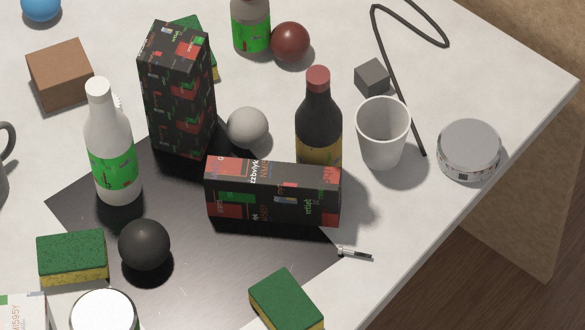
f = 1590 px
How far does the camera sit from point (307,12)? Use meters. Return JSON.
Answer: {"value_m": 2.26}
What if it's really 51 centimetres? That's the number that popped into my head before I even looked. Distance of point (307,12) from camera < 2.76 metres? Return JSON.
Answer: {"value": true}
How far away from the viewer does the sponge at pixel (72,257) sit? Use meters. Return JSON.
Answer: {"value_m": 2.01}
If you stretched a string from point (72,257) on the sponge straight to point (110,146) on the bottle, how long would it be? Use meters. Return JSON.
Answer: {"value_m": 0.15}
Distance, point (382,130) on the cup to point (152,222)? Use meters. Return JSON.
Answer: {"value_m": 0.34}
